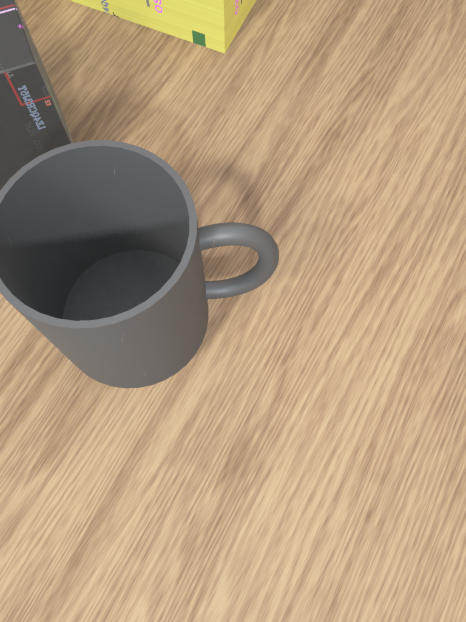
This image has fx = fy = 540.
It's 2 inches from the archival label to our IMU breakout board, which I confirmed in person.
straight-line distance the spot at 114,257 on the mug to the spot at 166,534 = 6.1 inches
